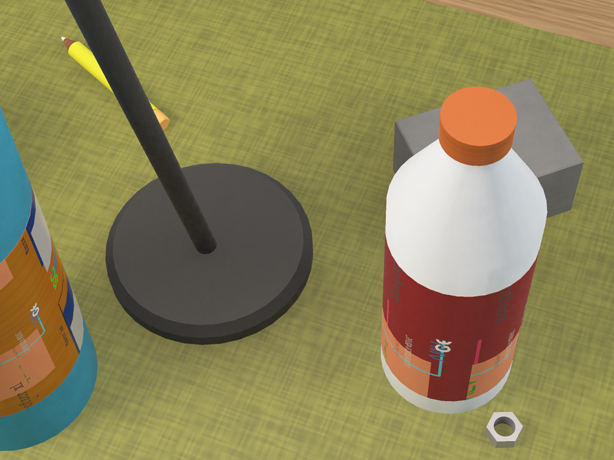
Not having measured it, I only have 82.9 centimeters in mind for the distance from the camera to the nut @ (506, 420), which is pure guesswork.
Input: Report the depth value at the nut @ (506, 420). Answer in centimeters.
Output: approx. 60.4 centimeters
